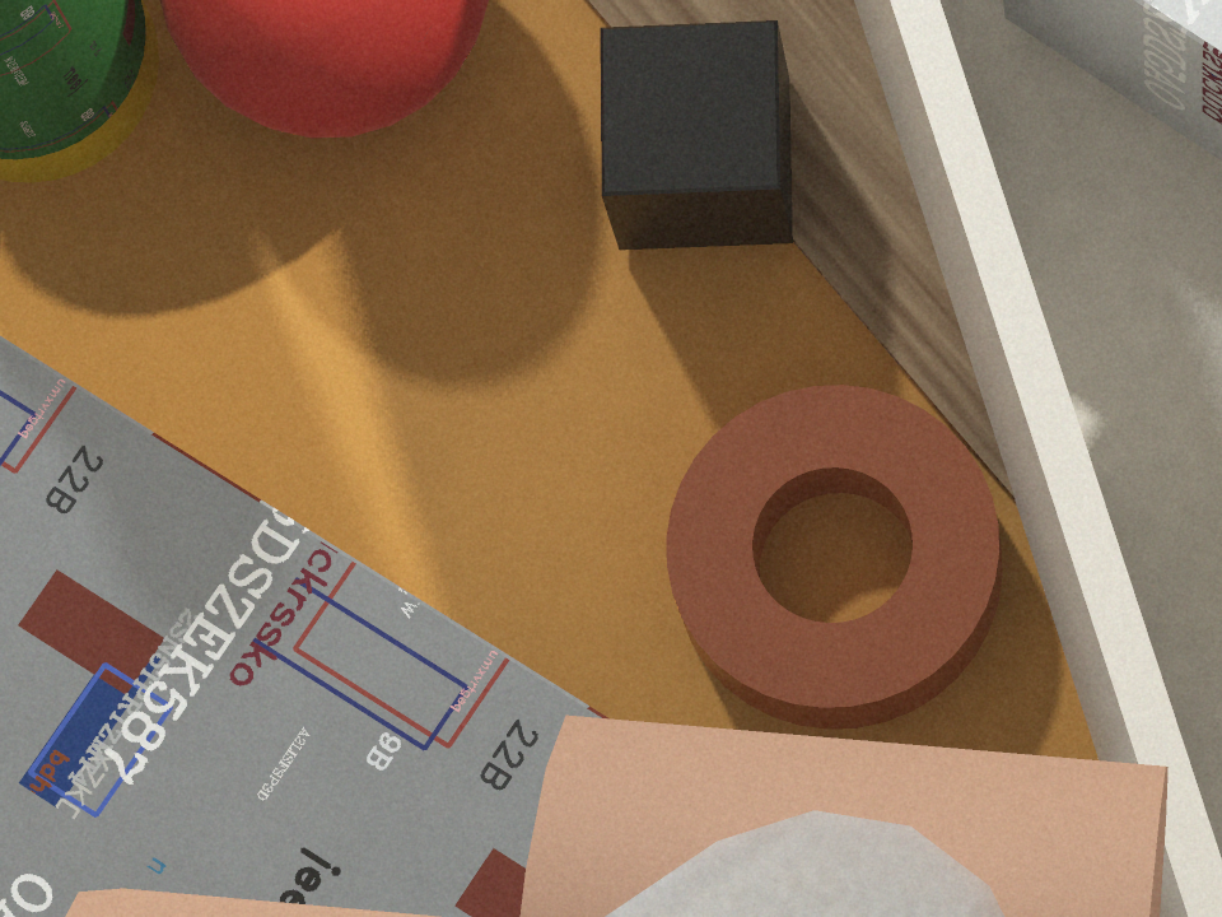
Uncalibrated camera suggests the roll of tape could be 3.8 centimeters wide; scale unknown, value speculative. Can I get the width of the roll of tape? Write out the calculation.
Distance ≈ 104.5 cm
Edges: (672, 592), (997, 522)
Size in the image = √((997 - 672)² + (592 - 522)²) = 332 px
Focal length ≈ 5260 px
Physical size = distance × size in the image / focal length = 104.5 × 332 / 5260 = 6.6 cm
